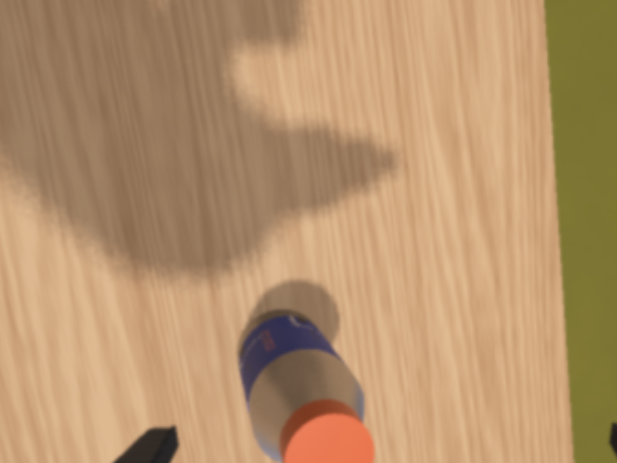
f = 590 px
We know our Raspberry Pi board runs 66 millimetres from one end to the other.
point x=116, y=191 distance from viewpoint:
284 millimetres
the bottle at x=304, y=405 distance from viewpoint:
199 millimetres
